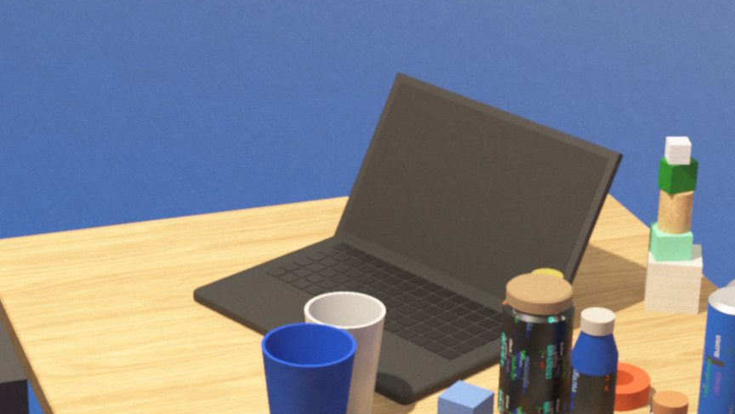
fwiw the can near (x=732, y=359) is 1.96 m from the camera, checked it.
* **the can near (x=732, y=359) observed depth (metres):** 1.96
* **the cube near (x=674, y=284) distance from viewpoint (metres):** 2.24
